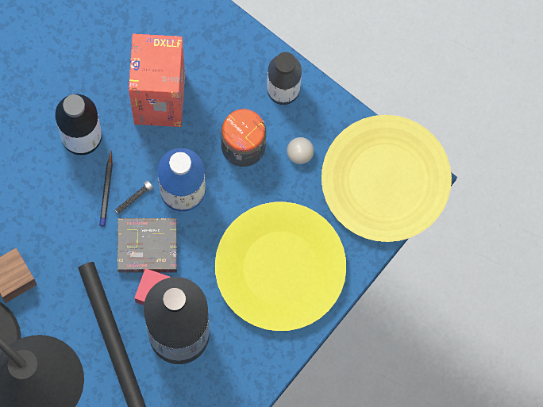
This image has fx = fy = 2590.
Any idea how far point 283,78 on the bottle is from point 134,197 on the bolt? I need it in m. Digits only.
0.29

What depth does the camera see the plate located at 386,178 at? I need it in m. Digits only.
3.81

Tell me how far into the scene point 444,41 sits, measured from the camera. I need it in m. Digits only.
4.7

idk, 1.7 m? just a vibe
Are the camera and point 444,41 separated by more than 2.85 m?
Yes

